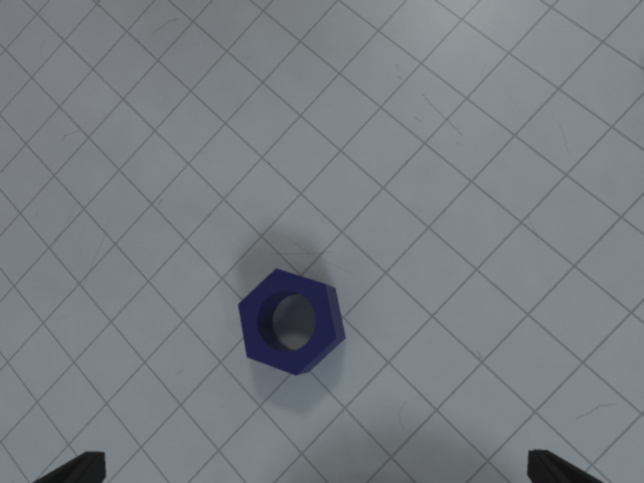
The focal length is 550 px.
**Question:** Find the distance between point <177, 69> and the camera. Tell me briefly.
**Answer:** The camera is separated from point <177, 69> by 27.9 cm.

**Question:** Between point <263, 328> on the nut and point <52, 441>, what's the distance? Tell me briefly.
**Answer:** The segment joining point <263, 328> on the nut and point <52, 441> has a length of 12.2 cm.

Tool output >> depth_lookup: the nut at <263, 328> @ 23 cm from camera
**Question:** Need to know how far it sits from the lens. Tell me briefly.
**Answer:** The range from the camera to the nut at <263, 328> is 23 cm.

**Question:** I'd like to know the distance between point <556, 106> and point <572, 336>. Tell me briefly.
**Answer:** As the crow flies, point <556, 106> to point <572, 336> is 9.5 cm.

